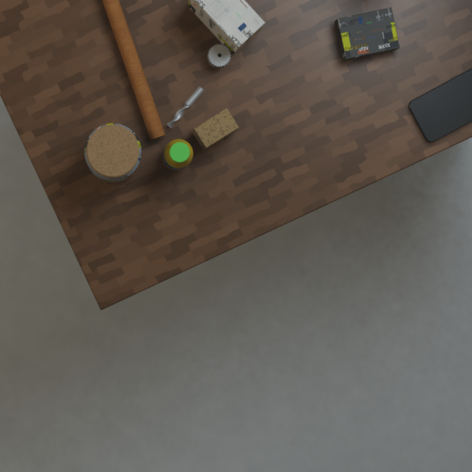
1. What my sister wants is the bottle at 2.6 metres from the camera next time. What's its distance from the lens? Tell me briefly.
The camera sees the bottle at a depth of 1.74 metres.
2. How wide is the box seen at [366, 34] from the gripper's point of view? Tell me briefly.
The true width of the box seen at [366, 34] is 0.09 metres.
